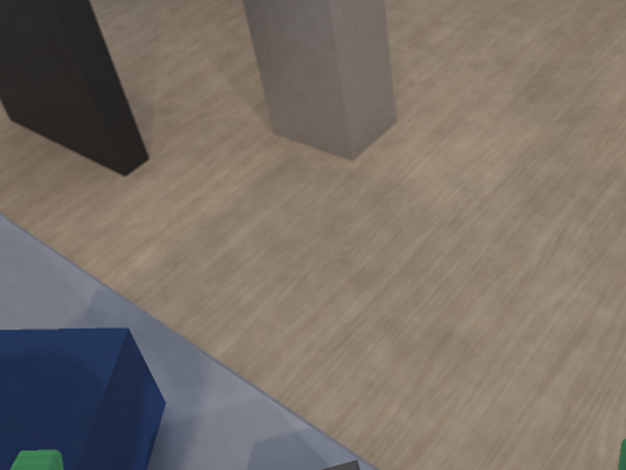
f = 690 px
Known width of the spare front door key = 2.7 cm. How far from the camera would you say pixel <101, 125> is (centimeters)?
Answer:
approx. 150.2 cm
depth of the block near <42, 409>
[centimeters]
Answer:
approx. 20.7 cm
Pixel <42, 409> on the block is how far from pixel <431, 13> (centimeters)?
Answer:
approx. 191.4 cm
